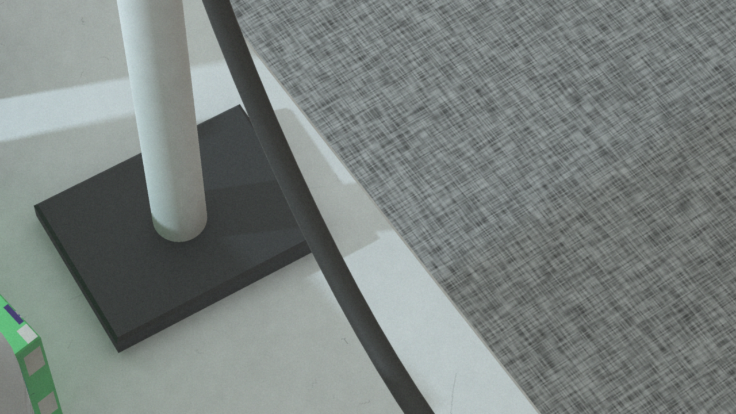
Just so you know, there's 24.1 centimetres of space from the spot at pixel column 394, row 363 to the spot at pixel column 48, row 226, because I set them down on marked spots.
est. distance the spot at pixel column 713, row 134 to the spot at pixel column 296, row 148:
75.5 centimetres
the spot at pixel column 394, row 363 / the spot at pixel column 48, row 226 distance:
24.1 centimetres
